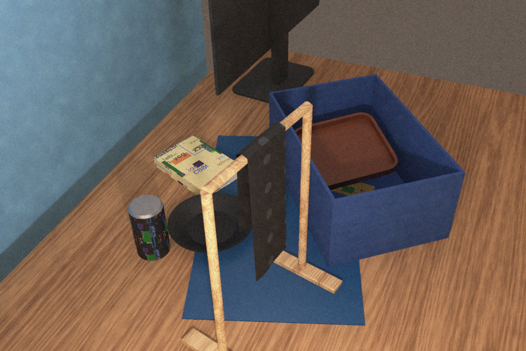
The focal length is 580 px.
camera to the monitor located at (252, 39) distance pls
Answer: 146.3 centimetres.
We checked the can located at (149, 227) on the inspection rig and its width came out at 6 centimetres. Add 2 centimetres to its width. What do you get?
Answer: 8 centimetres.
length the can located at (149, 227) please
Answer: 12.3 centimetres.
